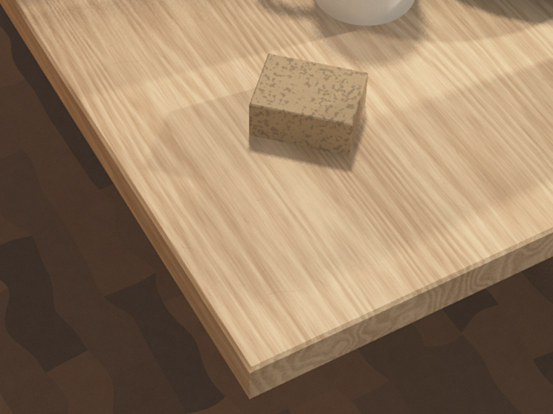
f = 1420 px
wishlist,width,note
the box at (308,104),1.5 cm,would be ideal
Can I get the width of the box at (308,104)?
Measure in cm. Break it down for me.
Depth ≈ 83.8 cm
Opposite edges: (254, 92), (361, 115)
Span in the image = √((361 - 254)² + (115 - 92)²) = 109 px
Physical span = depth × span in the image / focal length = 83.8 × 109 / 1420 = 6.4 cm
